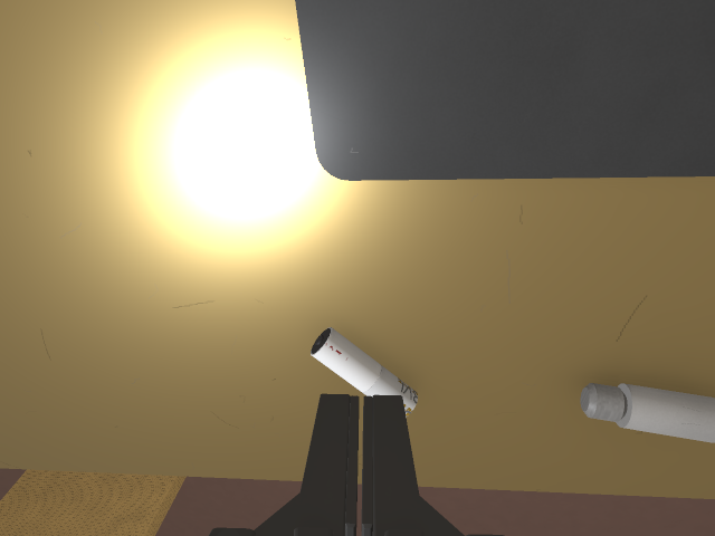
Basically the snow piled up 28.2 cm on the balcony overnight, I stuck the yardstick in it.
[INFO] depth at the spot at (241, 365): 22.5 cm
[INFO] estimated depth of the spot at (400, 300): 18.7 cm
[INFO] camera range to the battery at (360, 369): 19.4 cm
